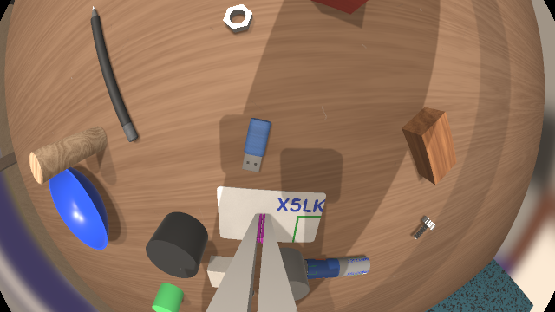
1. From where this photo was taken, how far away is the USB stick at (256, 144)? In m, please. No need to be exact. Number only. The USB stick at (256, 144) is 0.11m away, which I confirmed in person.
0.11
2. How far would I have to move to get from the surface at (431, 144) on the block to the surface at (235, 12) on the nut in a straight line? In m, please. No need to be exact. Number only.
0.15
